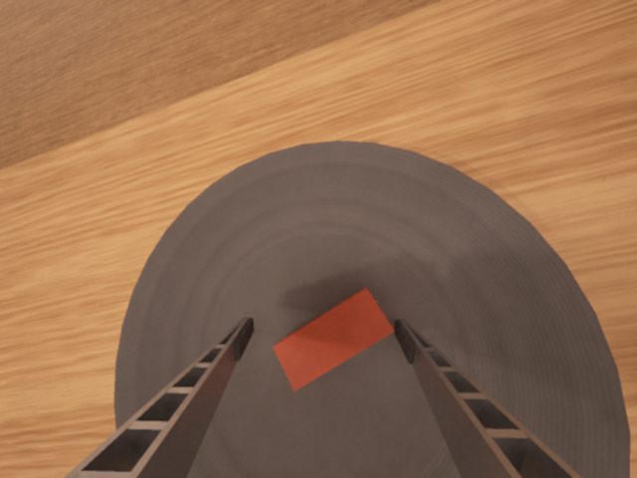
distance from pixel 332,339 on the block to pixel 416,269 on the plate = 6 cm
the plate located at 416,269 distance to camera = 12 cm
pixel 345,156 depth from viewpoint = 13 cm
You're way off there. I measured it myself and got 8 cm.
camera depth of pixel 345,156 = 8 cm
